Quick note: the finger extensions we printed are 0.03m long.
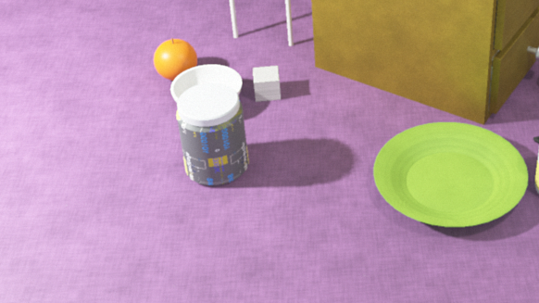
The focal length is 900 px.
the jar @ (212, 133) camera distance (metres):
1.21
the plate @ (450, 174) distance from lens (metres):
1.28
